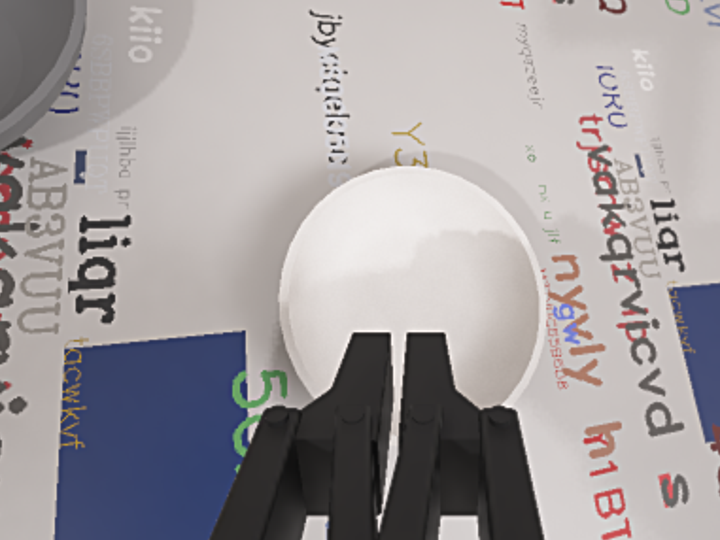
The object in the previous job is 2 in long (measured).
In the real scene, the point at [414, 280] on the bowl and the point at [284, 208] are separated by 2 in, point to point.
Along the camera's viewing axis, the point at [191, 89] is 8 in out.
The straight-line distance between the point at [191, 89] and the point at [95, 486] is 5 in.
